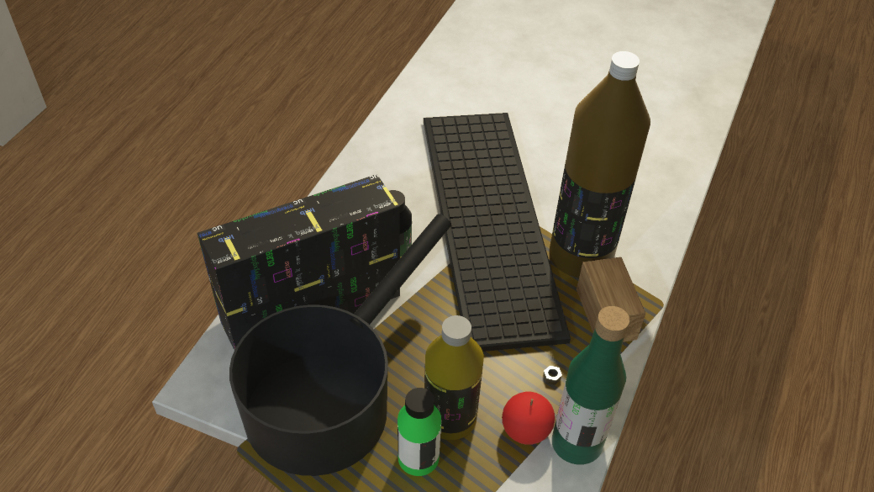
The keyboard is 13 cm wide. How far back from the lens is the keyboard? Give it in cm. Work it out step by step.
Actual span = 13.0 cm (given)
Endpoints: (446, 244), (537, 219)
Span in pixels = sqrt((537 - 446)**2 + (244 - 219)**2) = 94 px
Focal length ~ 900 px
Distance from the camera = focal length * actual span / span in pixels = 900 * 13.0 / 94 = 124.5 cm
